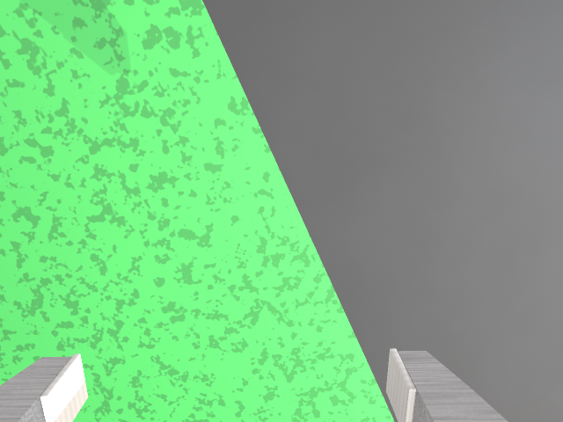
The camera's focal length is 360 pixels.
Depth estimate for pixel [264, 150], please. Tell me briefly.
The camera is separated from pixel [264, 150] by 17.8 cm.

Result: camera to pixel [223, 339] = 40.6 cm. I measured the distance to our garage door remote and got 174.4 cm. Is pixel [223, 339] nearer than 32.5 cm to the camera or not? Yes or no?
no

